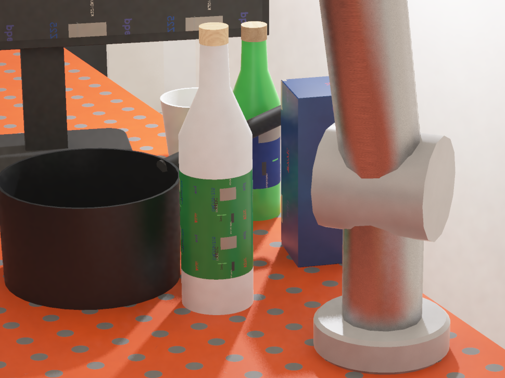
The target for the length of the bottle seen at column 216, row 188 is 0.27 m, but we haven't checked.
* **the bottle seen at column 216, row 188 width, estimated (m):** 0.07
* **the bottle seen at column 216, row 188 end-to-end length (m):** 0.31
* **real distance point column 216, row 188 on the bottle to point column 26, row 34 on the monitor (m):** 0.57
